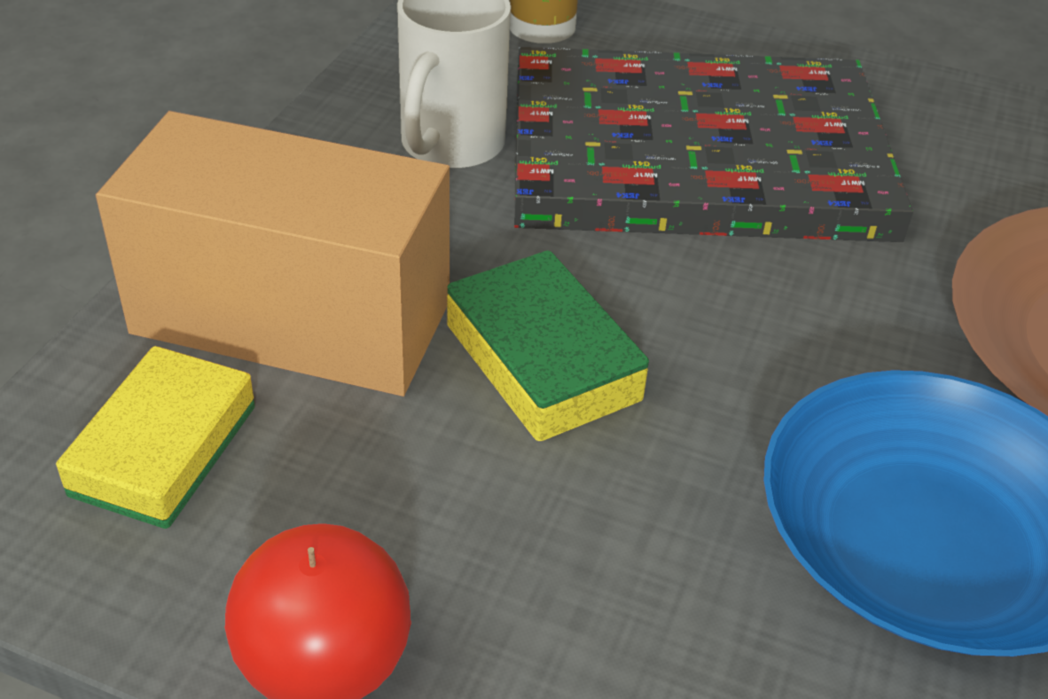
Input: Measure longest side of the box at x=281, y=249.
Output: 0.189 metres.
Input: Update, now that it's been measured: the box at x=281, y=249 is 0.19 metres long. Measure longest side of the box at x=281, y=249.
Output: 0.19 metres.
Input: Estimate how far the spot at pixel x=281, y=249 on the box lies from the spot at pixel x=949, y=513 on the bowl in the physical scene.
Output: 0.366 metres.
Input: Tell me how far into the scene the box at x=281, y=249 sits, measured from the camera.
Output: 0.643 metres.
